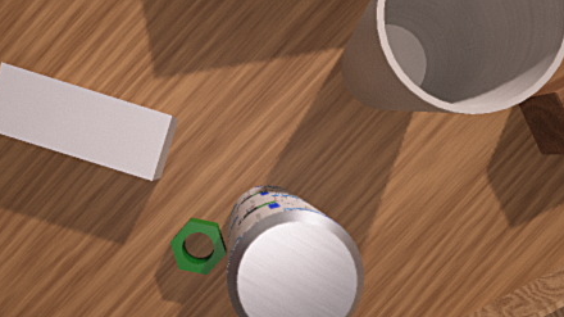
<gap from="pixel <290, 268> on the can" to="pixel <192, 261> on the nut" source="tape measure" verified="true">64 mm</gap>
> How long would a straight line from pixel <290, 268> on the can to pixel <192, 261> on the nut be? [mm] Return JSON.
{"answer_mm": 64}
